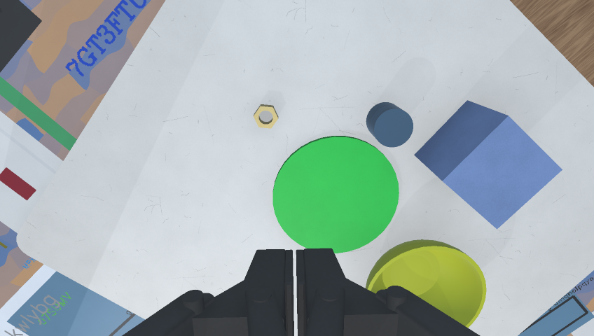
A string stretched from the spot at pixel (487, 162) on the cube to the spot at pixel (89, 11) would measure 288 mm.
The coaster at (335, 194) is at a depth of 318 mm.
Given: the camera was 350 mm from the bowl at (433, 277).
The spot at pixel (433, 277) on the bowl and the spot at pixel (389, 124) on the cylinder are 158 mm apart.
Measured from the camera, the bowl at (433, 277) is 350 mm away.
